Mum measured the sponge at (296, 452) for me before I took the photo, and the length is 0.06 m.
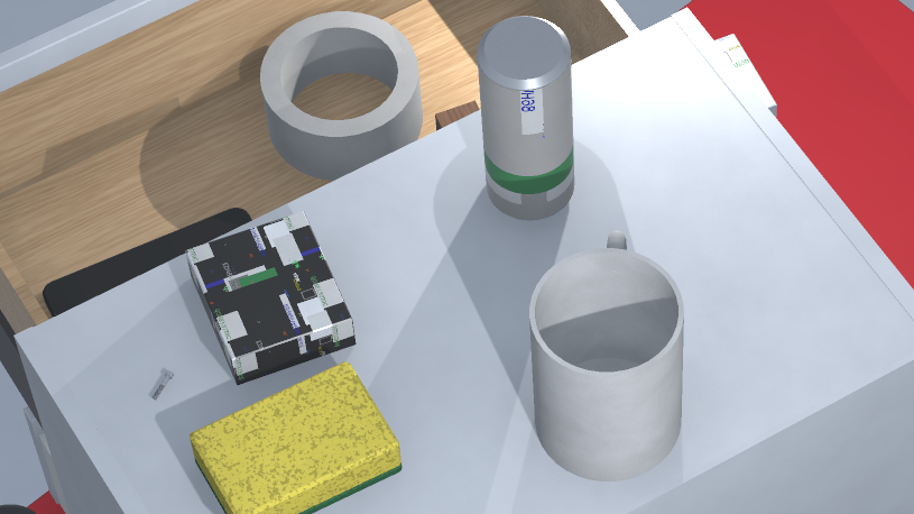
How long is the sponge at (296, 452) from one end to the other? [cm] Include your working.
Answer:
Physical size ≈ 6.0 cm (given)
So the length is 6.0 cm.
